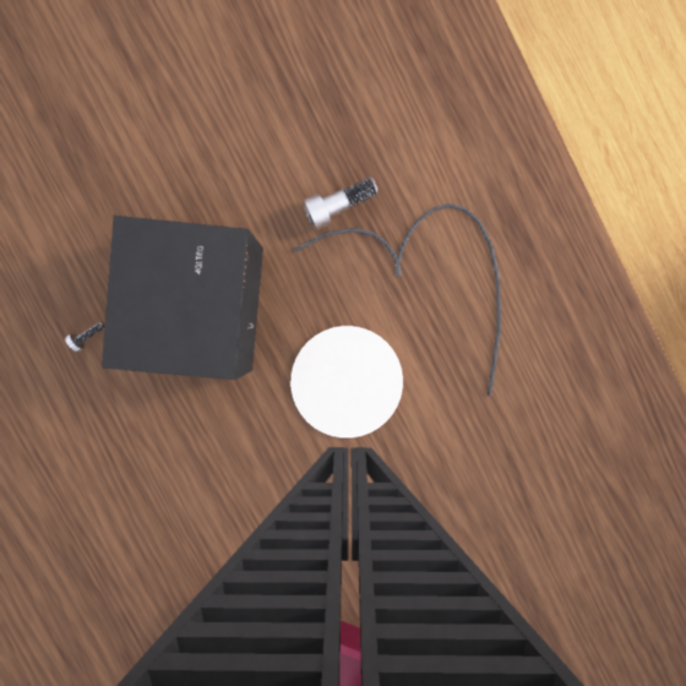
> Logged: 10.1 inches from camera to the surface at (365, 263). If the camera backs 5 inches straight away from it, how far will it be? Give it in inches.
That would be 15.1 inches.
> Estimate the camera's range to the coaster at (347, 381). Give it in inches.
It's 10 inches away.
